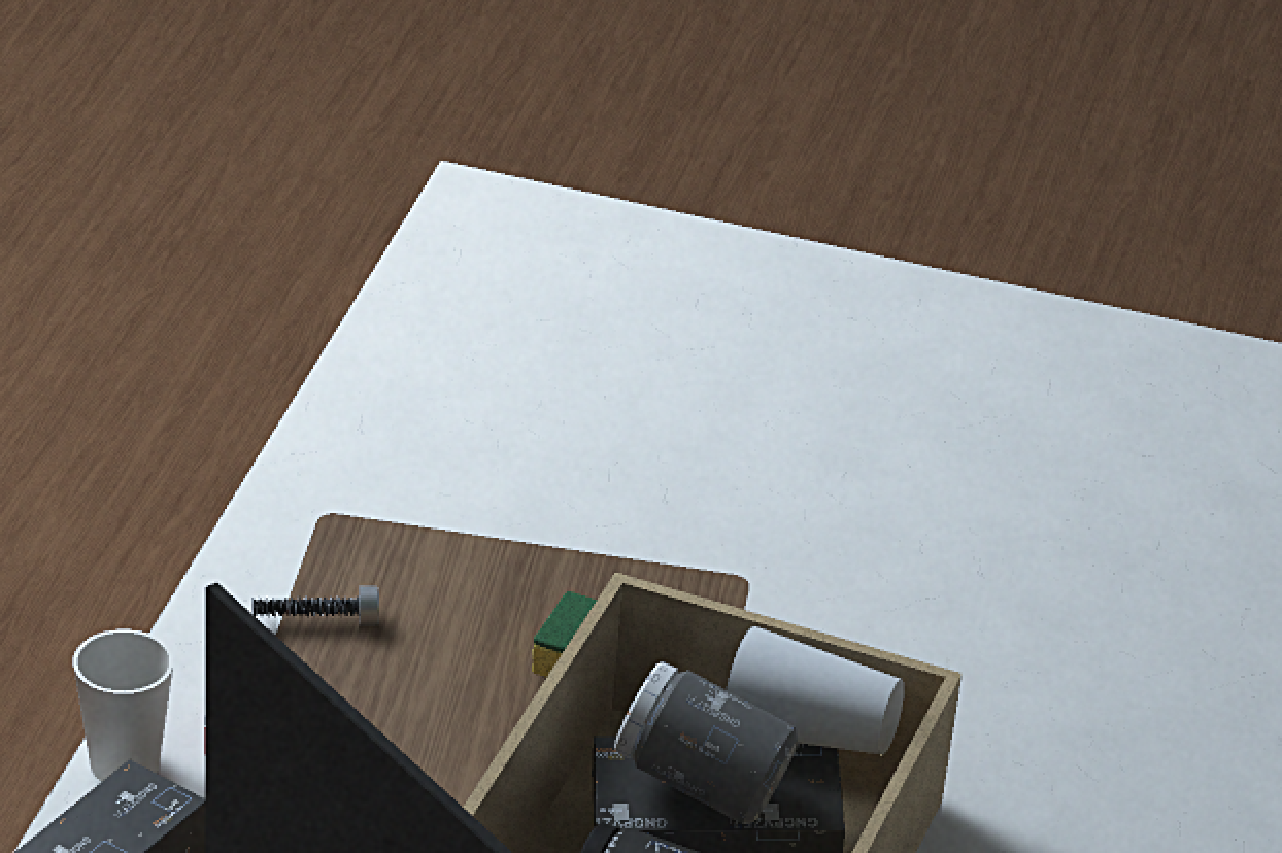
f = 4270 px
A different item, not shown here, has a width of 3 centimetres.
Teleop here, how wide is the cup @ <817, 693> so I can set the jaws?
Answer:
About 7 centimetres.
